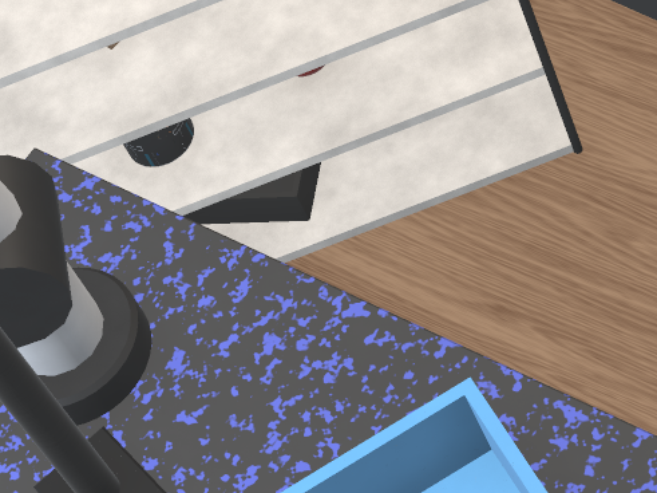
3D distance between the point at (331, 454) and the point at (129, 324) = 18 cm.
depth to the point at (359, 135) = 241 cm.
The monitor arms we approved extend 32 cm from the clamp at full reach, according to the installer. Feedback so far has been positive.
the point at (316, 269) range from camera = 252 cm.
